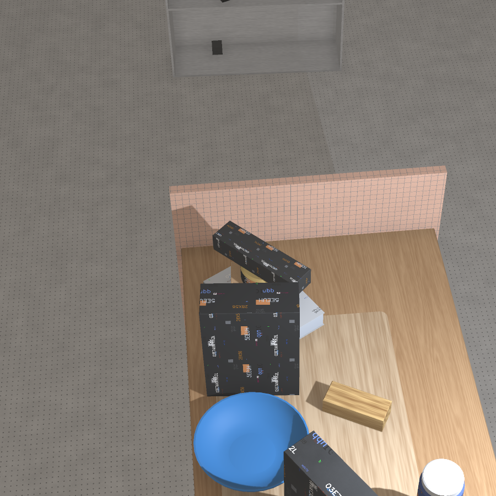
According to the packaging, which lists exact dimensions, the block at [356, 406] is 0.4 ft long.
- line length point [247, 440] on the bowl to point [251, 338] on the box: 0.7 ft
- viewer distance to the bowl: 6.6 ft
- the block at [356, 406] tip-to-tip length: 0.4 ft
